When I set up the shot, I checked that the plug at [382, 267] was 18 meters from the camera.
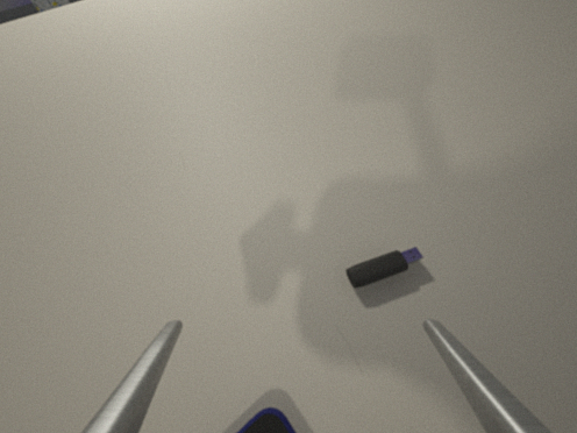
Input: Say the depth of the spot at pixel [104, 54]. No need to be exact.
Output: I'd say 0.37 meters.
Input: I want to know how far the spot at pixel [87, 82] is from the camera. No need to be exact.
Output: Close to 0.33 meters.
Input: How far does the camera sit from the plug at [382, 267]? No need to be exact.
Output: Roughly 0.16 meters. The 18 meters figure must have the wrong number or unit.
